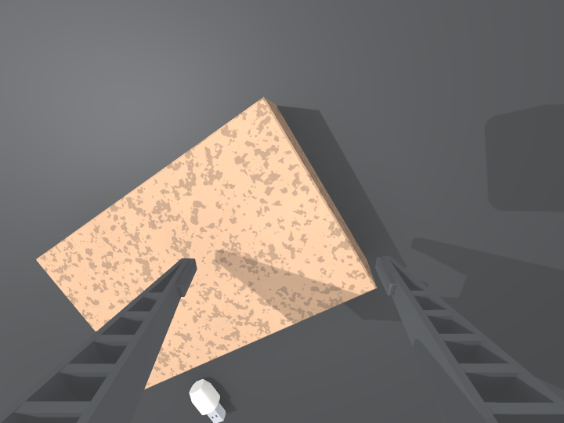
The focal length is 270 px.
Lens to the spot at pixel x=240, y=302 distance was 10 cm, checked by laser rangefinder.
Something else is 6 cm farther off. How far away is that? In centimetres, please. 16 cm.
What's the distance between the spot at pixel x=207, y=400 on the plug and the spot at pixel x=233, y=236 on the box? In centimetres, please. 10 cm.
